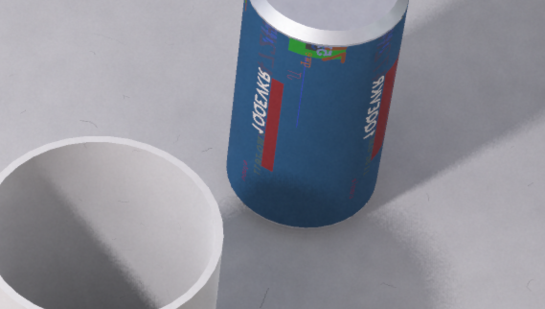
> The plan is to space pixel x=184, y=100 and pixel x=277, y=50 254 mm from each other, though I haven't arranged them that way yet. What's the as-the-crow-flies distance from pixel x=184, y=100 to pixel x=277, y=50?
131 mm
